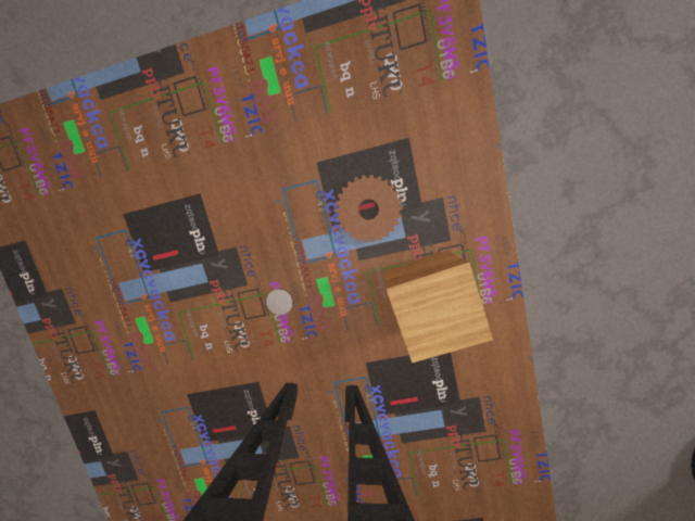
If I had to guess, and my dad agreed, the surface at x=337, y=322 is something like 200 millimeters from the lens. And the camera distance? ~222 millimeters.
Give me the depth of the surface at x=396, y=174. ~199 millimeters.
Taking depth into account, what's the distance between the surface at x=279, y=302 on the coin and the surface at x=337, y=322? ~48 millimeters.
